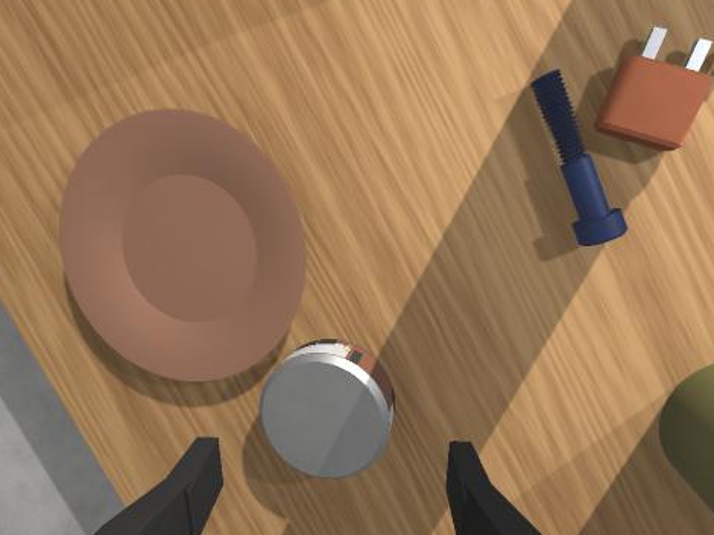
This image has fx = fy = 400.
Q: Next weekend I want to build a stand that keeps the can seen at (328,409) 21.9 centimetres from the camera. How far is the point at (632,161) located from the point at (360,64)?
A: 16.5 centimetres.
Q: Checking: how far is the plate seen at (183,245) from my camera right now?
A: 28.3 centimetres.
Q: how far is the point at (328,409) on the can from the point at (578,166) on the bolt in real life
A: 19.6 centimetres.
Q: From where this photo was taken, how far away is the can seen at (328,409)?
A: 24.5 centimetres.
